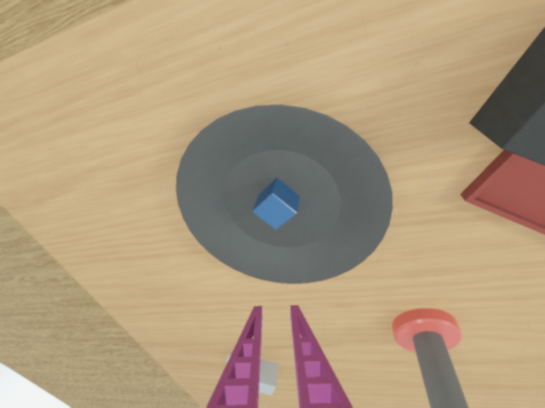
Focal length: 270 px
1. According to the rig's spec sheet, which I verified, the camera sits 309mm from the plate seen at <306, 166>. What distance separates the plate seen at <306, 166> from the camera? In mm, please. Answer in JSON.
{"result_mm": 309}
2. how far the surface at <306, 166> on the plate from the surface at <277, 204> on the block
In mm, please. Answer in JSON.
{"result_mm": 56}
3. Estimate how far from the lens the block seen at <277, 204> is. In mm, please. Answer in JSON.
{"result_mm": 300}
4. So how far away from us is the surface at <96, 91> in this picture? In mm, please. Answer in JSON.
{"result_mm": 302}
